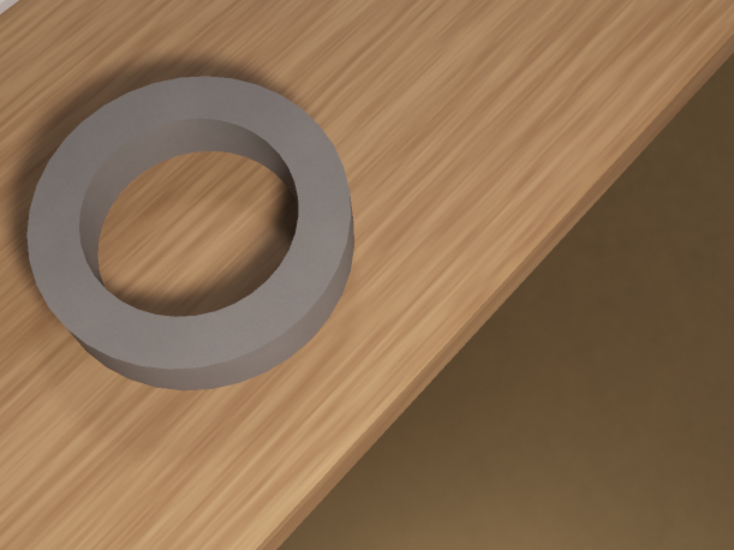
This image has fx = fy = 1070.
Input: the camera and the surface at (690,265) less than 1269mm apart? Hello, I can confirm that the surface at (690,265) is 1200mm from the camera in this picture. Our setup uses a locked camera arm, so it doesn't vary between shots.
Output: Yes.
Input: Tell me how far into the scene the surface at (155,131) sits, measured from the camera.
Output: Roughly 347mm.
